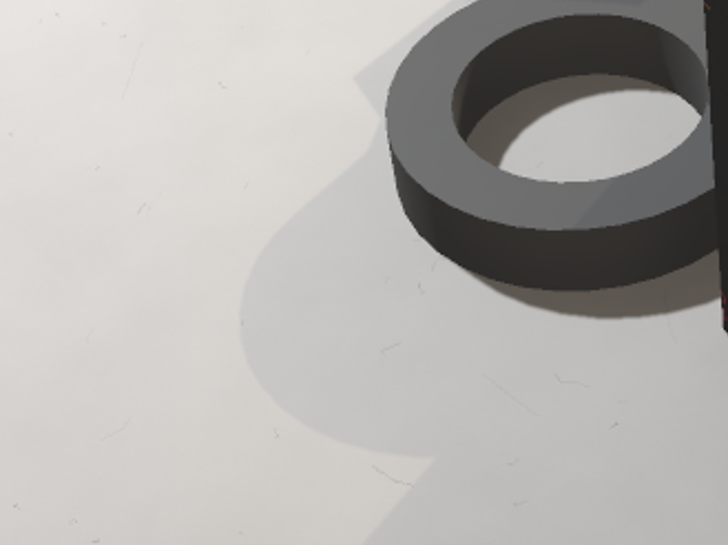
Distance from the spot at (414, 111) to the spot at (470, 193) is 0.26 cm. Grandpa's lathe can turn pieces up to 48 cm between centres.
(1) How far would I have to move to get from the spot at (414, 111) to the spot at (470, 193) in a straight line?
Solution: 0.26 cm can't be right. It looks like about 4.1 cm.
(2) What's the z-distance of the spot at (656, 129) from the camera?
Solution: 79.2 cm
